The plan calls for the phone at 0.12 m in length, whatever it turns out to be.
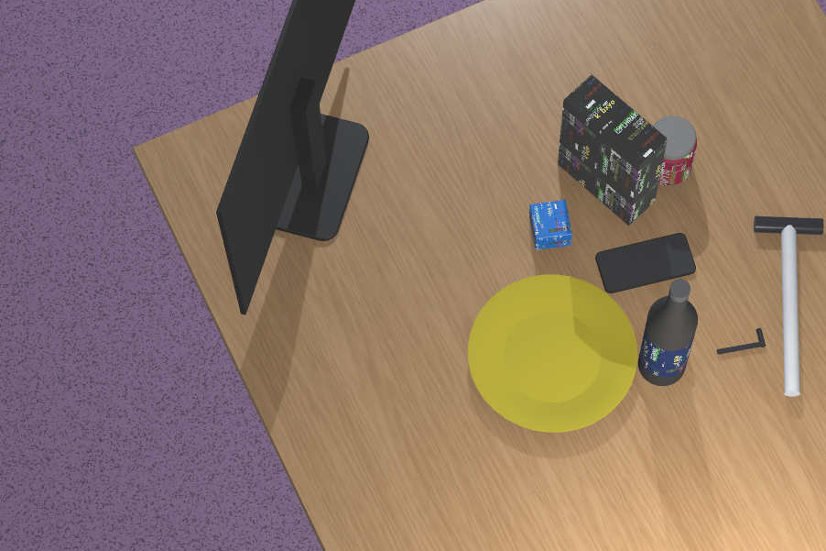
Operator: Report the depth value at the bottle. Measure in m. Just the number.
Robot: 3.17
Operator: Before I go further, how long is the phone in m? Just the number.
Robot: 0.15
